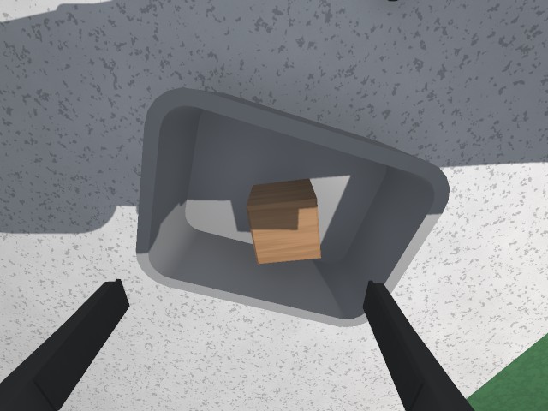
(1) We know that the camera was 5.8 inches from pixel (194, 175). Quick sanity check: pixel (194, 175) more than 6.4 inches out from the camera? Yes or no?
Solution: No
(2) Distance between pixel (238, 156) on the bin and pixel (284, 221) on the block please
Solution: 2 inches
